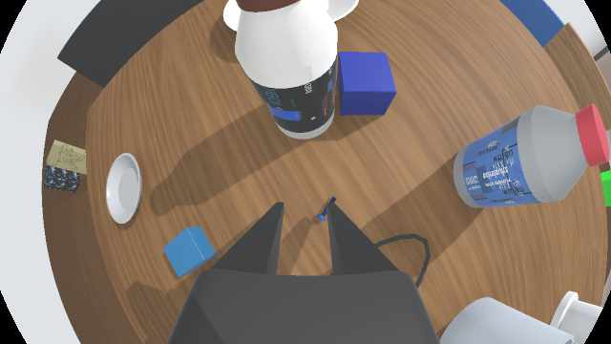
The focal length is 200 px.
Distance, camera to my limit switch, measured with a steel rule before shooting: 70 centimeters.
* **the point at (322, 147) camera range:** 16.2 centimeters.
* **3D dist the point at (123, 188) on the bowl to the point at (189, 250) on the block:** 13.8 centimeters.
